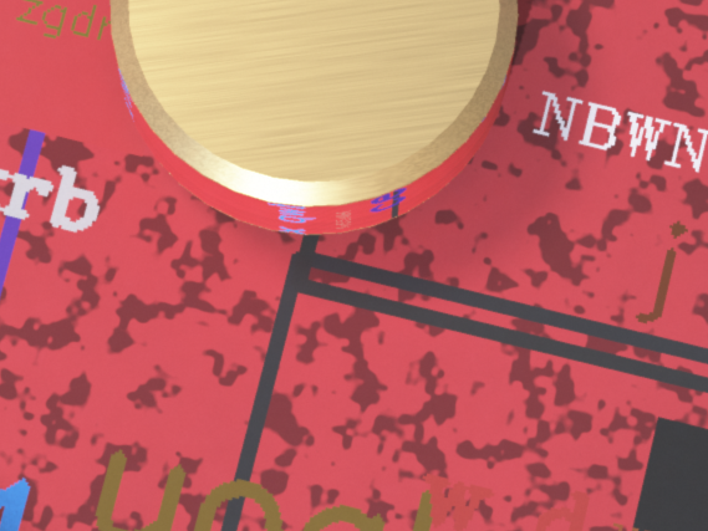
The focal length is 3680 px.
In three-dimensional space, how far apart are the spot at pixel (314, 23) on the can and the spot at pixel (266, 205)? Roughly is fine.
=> 4 cm.
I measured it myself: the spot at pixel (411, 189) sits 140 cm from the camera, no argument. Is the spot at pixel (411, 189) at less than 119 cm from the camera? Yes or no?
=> No.
